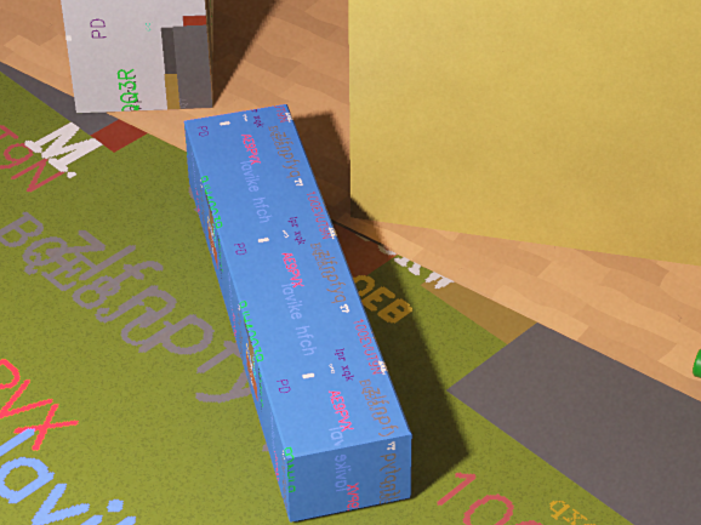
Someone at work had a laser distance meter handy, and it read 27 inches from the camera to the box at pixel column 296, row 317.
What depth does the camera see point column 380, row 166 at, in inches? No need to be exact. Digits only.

30

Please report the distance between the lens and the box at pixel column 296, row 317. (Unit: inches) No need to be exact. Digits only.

27

